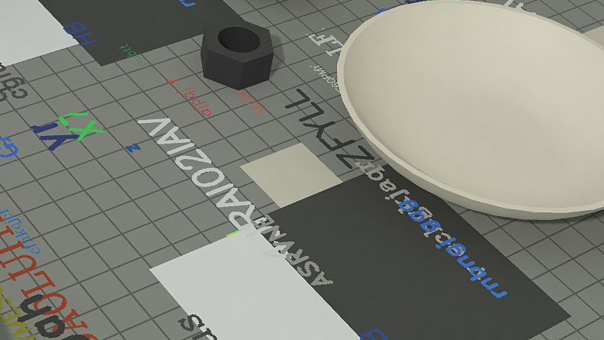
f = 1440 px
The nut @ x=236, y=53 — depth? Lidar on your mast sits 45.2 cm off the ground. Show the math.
Real size ≈ 3.4 cm
Edge pixels: (201, 47), (272, 60)
Size in the image = √((272 − 201)² + (60 − 47)²) = 72 px
Depth = focal length × real size ÷ size in the image = 1440 × 3.4 ÷ 72 = 68.0 cm
